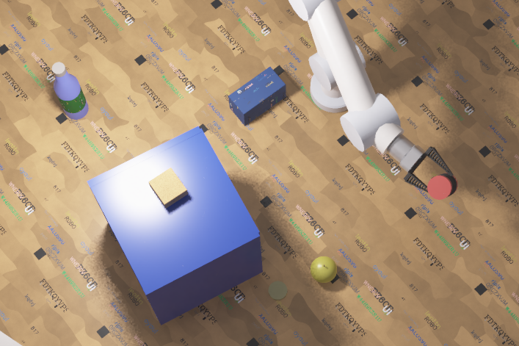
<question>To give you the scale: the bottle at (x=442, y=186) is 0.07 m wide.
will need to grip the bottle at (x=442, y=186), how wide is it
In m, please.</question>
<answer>0.07 m</answer>
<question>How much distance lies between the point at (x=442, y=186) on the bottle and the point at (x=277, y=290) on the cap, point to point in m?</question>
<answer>about 0.66 m</answer>
